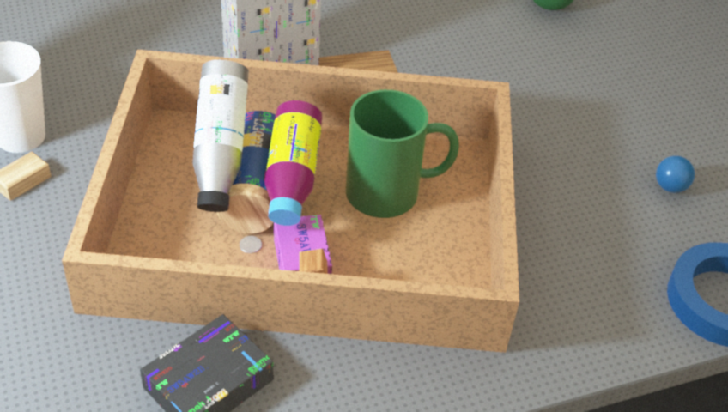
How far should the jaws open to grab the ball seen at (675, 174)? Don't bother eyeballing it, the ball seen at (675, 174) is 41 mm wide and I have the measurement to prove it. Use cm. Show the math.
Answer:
Actual size ≈ 4.1 cm (your figure)
There's nothing to calculate: the width is 4.1 cm.
